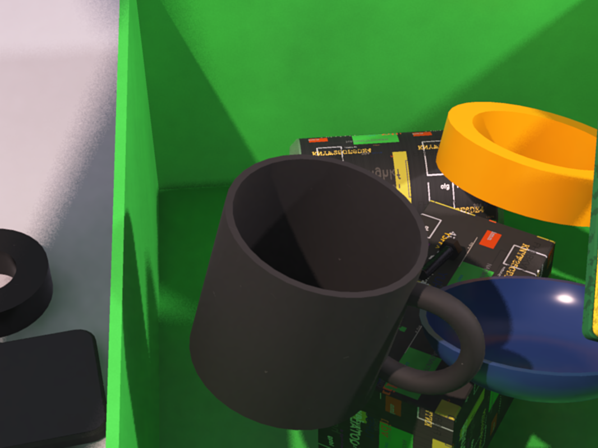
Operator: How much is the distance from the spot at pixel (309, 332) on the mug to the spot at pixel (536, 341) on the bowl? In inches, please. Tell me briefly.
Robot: Around 5.9 inches, point to point.
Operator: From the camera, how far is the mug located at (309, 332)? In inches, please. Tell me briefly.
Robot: About 22 inches.
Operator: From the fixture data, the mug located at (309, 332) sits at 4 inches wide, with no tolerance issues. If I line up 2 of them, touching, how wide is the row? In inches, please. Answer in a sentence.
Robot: Going by the figure you gave, it's 8 inches.
